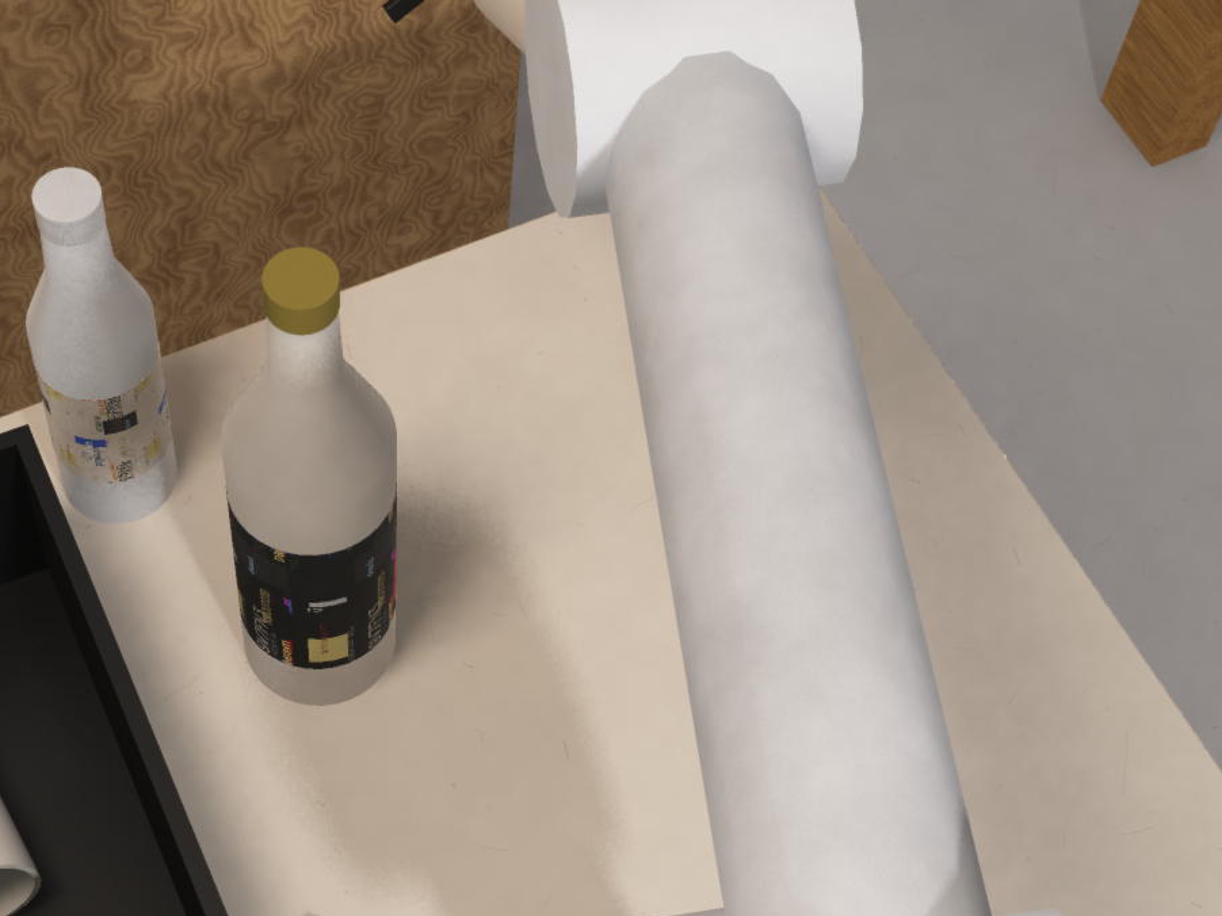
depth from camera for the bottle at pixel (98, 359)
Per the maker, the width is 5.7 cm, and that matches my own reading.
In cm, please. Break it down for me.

Actual size = 5.7 cm (your figure)
Endpoints: (33, 354), (156, 335)
Size in pixels = sqrt((156 - 33)^2 + (354 - 335)^2) = 124 px
Focal length: about 2360 px
Distance = focal length * actual size / size in pixels = 2360 * 5.7 / 124 = 108.5 cm
